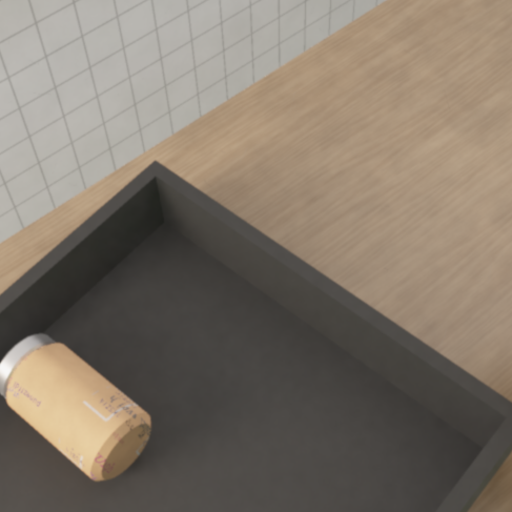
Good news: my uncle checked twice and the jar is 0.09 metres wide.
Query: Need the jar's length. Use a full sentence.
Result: The true length of the jar, not its pixel size, is 0.186 metres.
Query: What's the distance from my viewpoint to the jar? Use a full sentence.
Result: The camera sees the jar at a depth of 1.004 metres.
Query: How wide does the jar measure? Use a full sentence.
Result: The physical width of the jar comes out to 0.09 metres.
